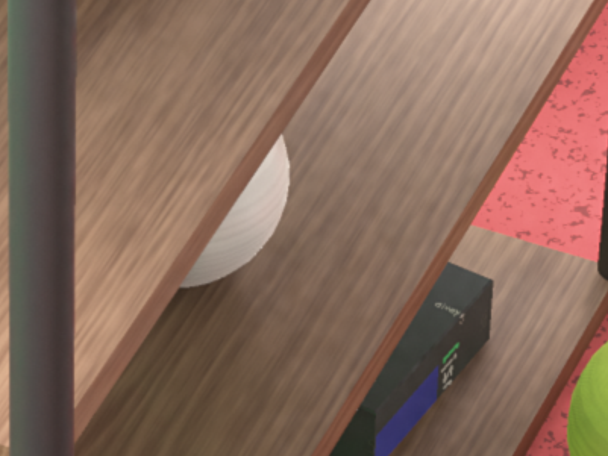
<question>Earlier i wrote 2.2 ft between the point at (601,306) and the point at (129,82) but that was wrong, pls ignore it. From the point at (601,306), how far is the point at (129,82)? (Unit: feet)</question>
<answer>1.5 ft.</answer>
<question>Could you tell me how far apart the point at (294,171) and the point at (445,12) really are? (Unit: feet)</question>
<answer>0.3 ft.</answer>
